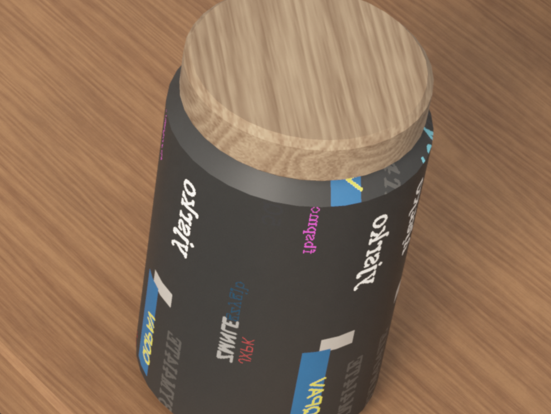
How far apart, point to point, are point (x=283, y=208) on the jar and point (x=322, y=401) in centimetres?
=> 8.3
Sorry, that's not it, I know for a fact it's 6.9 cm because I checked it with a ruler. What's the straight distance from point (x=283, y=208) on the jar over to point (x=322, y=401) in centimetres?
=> 6.9
